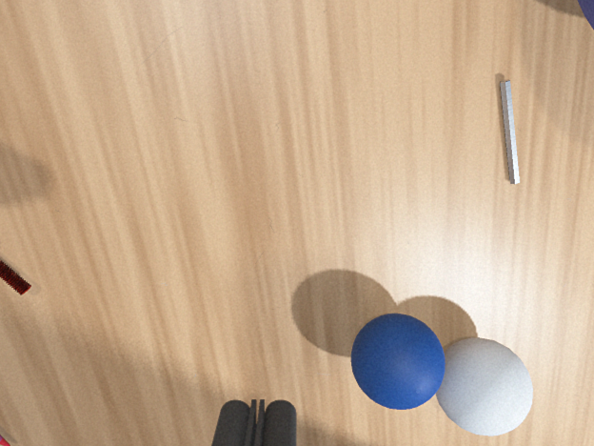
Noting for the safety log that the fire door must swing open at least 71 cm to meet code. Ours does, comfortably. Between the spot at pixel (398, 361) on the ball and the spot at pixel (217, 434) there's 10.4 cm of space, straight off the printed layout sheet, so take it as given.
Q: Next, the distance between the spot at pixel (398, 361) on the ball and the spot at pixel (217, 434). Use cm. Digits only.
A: 10.4
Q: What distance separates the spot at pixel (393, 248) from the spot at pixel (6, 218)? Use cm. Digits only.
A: 17.6
